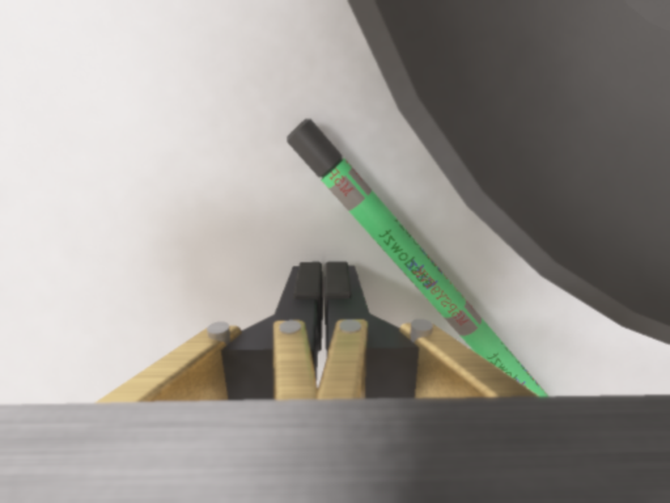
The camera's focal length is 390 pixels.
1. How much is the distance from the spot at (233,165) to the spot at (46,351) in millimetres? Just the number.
98
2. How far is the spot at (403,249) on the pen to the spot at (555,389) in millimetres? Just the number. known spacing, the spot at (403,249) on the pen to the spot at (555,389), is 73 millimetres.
73
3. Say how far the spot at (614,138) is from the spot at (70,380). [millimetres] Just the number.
173
